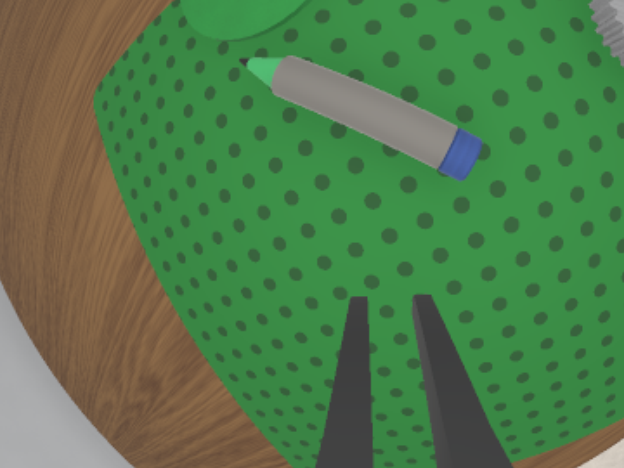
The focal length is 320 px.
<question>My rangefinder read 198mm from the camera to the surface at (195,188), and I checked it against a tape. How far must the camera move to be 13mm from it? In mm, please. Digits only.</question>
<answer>185</answer>
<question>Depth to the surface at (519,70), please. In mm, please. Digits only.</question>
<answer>116</answer>
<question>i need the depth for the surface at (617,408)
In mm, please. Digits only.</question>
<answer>135</answer>
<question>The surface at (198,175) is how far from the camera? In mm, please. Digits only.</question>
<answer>195</answer>
